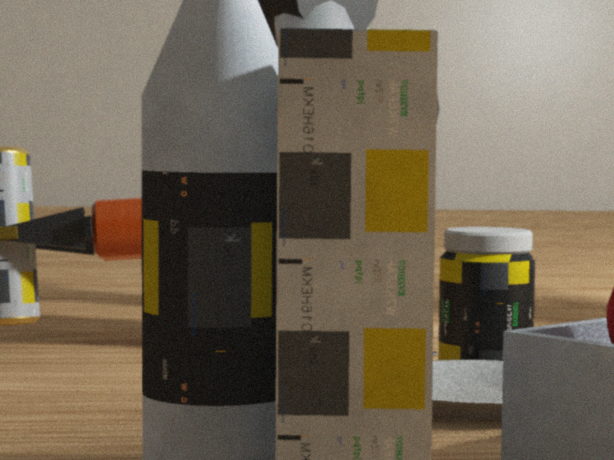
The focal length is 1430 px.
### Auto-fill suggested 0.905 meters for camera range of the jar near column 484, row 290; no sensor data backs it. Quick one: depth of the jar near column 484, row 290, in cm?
roughly 98 cm

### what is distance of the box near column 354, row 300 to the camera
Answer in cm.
roughly 53.9 cm

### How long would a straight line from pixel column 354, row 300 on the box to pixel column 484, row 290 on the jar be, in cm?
roughly 45.4 cm

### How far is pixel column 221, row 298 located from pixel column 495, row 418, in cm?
roughly 24 cm

